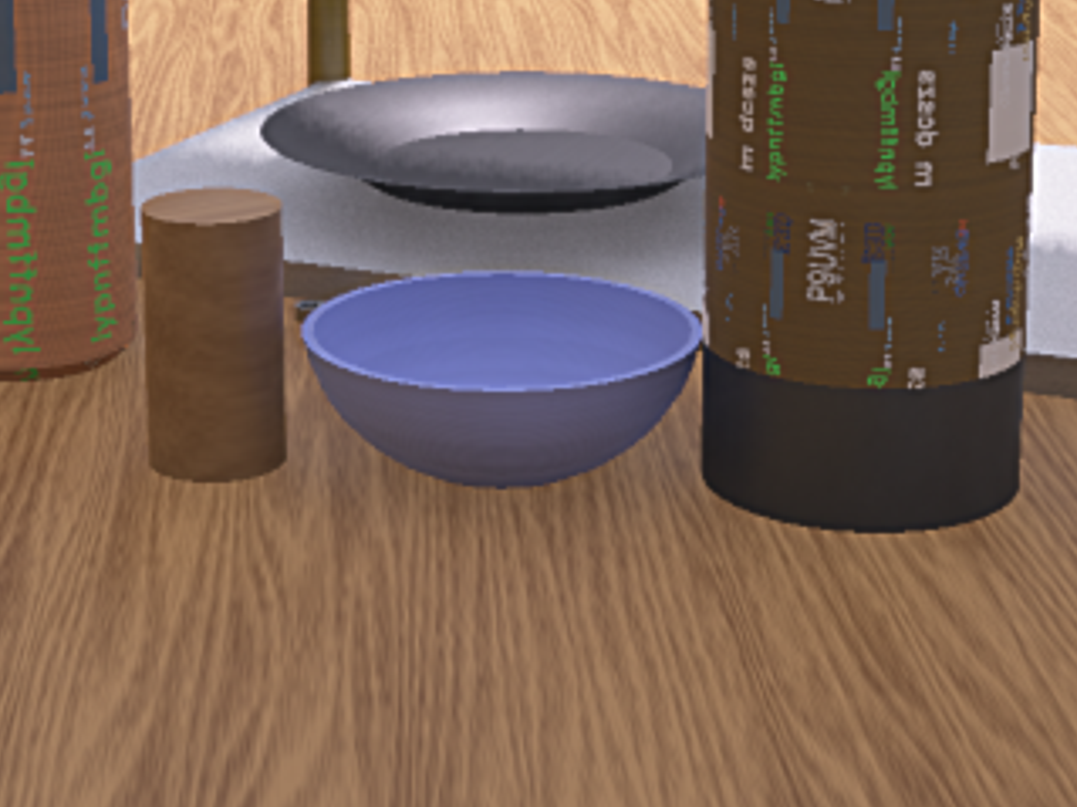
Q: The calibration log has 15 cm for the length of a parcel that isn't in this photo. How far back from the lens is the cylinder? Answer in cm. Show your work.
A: Actual size ≈ 8.0 cm
Edges: (211, 190), (217, 480)
Apparent size = √((217 - 211)² + (480 - 190)²) = 290 px
Focal length ≈ 2780 px
Distance from the camera = focal length × actual size / apparent size = 2780 × 8.0 / 290 = 76.7 cm
